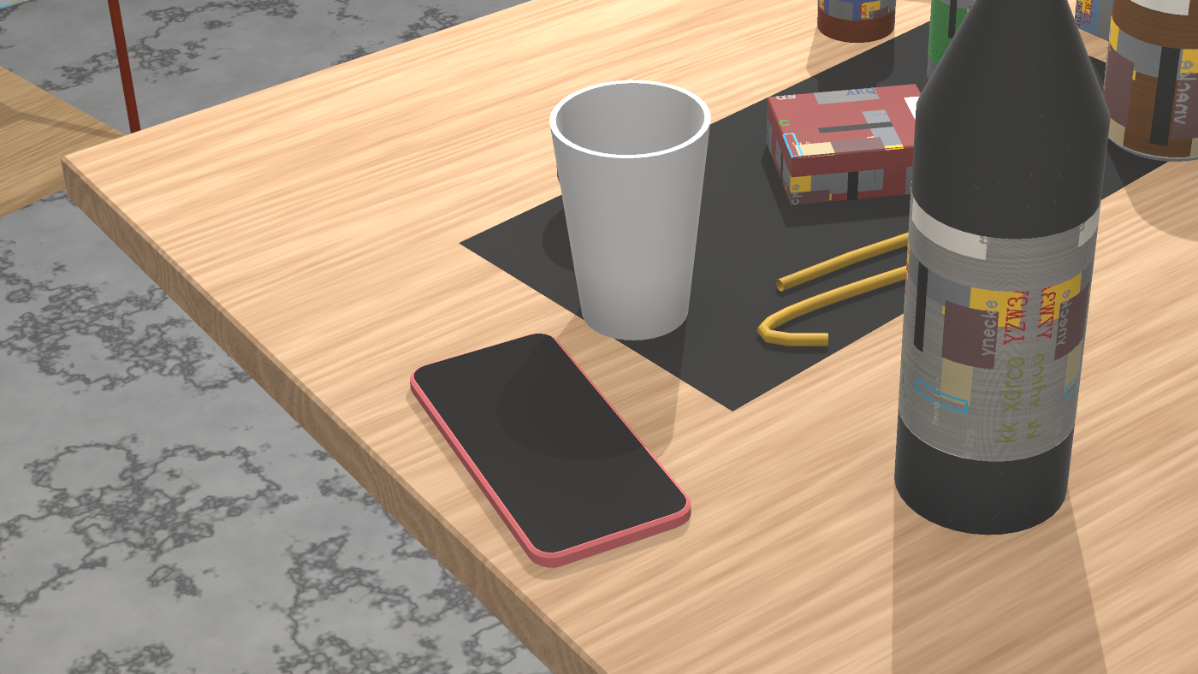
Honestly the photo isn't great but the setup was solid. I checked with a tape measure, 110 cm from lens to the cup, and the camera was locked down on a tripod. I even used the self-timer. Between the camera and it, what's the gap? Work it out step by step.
Distance from the camera = 110.0 cm (given)
No estimate is needed, so the answer is 110.0 cm.
